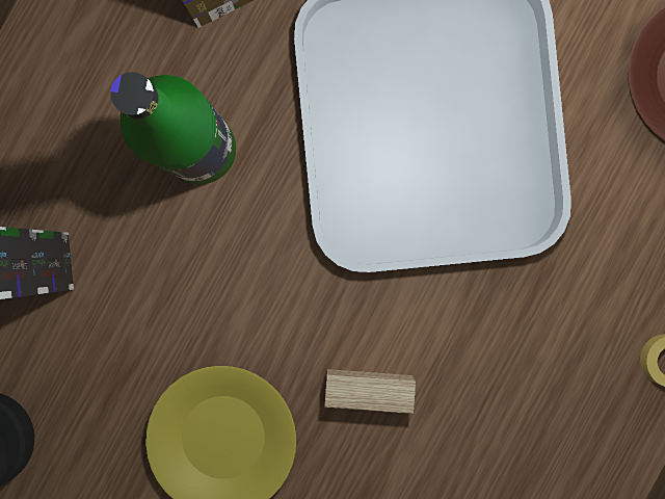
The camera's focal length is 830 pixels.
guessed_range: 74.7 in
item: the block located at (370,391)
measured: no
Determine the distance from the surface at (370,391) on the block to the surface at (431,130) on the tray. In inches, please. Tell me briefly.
roughly 11 in
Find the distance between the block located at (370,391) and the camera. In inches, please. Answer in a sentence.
That's 32.9 in.
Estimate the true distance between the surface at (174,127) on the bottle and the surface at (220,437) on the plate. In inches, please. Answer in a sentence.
It's about 14.5 in.
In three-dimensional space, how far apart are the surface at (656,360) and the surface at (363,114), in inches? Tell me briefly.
15.7 in or so.
